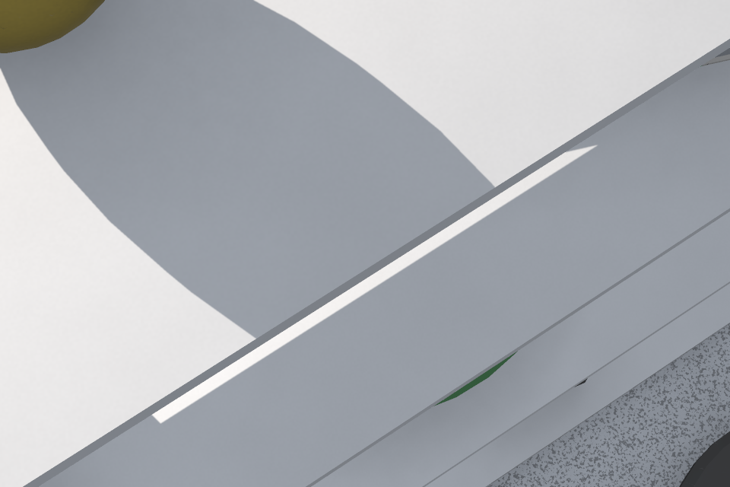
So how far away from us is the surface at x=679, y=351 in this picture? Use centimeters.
About 80.4 cm.

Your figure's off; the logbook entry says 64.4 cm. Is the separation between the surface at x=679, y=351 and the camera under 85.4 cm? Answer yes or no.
Yes.

